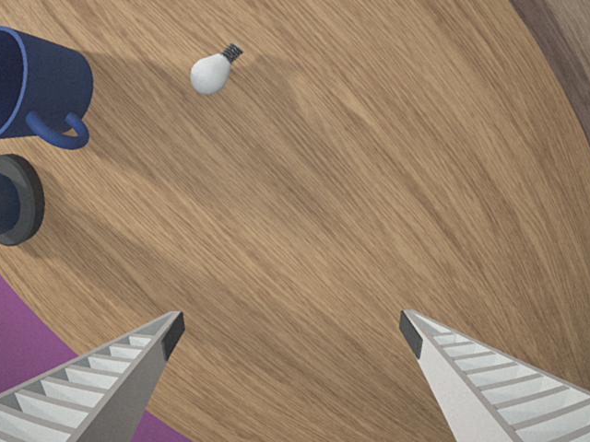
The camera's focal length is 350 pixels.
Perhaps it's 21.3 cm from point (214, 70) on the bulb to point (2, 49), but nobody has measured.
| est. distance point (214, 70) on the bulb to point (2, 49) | 17.8 cm |
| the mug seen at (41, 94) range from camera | 18.1 cm |
